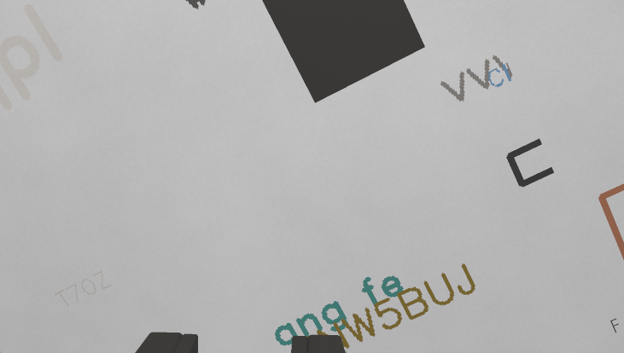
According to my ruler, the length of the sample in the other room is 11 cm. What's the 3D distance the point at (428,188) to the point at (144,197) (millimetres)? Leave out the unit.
78

